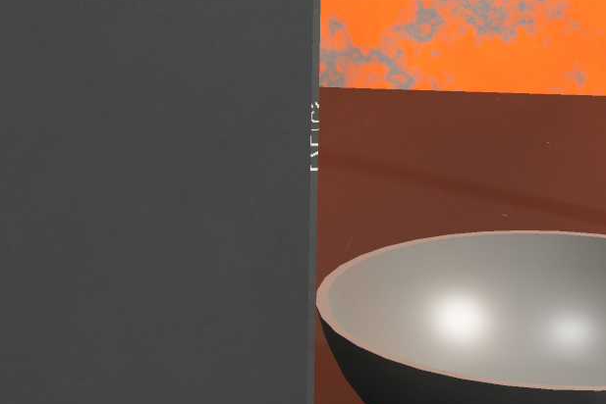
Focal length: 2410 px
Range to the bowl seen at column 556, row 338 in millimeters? Roughly 727 mm
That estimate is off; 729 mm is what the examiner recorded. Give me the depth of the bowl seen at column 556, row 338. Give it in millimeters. 729 mm
